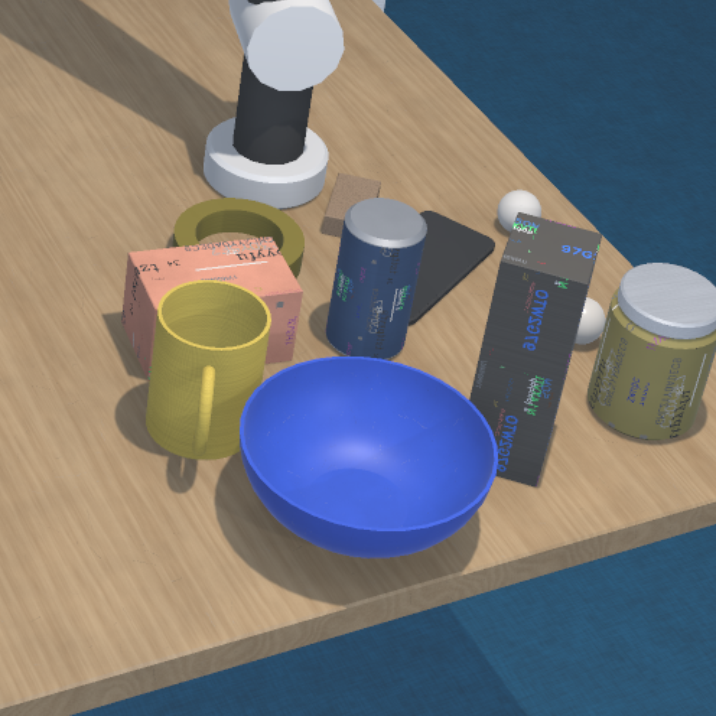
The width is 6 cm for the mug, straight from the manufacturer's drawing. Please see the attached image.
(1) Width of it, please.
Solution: 6 cm
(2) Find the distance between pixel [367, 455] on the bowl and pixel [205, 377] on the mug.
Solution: 12 cm
